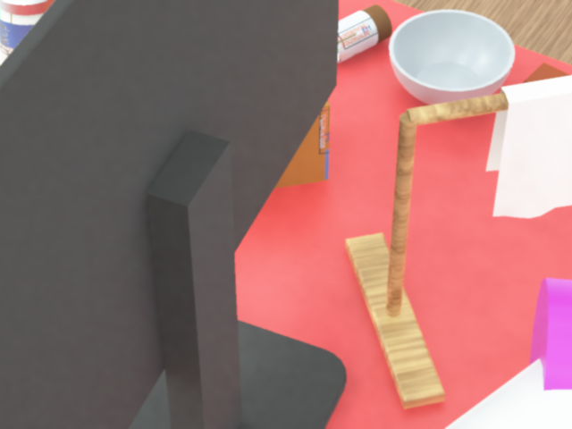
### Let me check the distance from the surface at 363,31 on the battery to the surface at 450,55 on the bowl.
roughly 8 cm

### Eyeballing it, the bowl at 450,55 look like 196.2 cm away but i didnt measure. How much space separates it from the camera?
roughly 129.7 cm

